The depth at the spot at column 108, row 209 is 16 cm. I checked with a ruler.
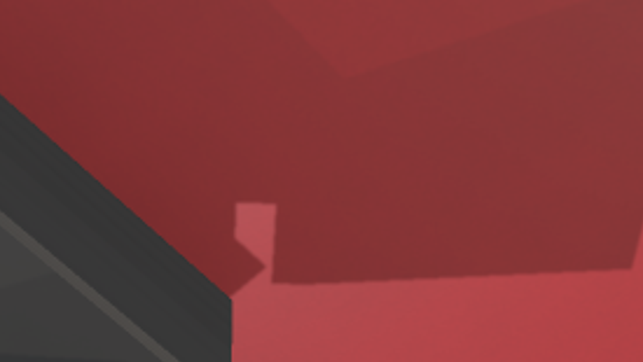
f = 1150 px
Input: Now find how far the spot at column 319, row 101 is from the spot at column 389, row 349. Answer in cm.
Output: 4.6
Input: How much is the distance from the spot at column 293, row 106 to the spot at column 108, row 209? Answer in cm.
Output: 3
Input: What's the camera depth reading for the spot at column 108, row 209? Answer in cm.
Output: 16
